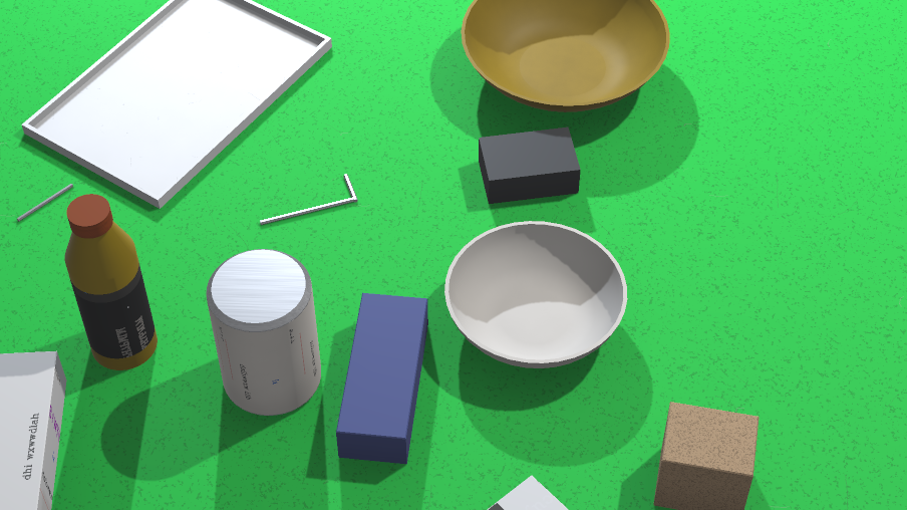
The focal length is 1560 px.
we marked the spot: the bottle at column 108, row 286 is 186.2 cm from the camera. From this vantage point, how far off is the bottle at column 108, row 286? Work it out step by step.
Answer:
Depth = 186.2 cm (from the question)
There's nothing to calculate: the depth is 186.2 cm.
